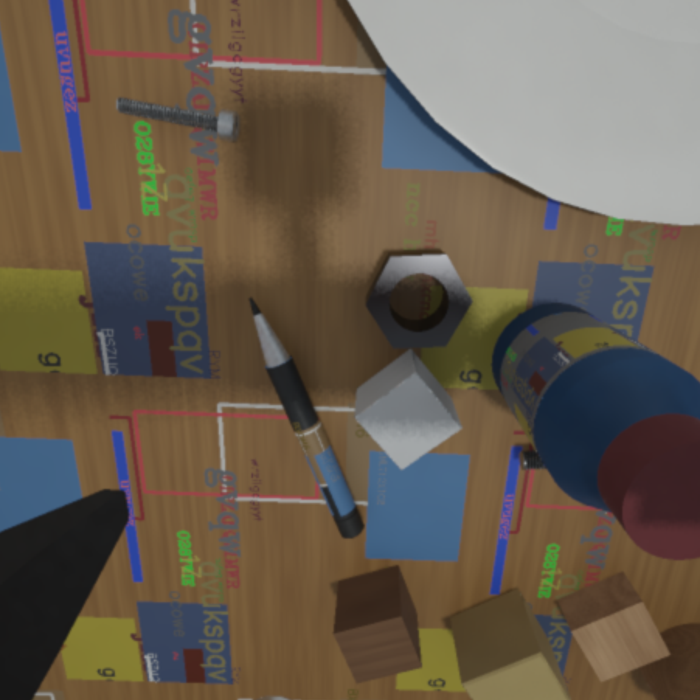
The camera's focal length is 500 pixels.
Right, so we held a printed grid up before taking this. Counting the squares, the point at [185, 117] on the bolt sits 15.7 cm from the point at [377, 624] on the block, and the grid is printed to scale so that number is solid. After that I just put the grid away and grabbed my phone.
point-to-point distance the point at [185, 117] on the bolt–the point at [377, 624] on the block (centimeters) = 15.7
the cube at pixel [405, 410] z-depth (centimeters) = 13.6
